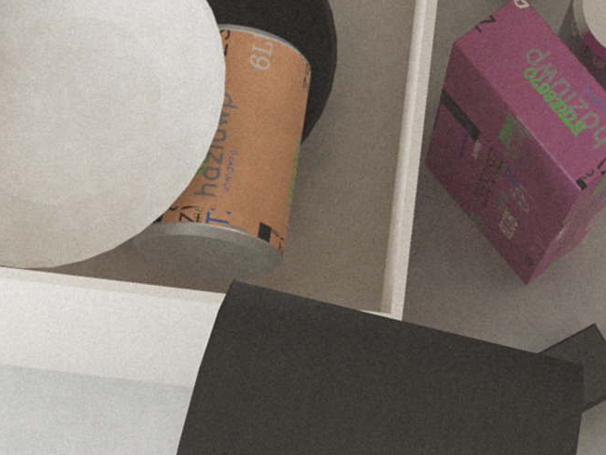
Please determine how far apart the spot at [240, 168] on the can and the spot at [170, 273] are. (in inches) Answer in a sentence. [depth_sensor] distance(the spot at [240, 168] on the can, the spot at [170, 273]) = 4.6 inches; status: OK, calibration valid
That's given as 4.6 inches.
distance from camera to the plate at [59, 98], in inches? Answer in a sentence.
The depth is 28 inches.
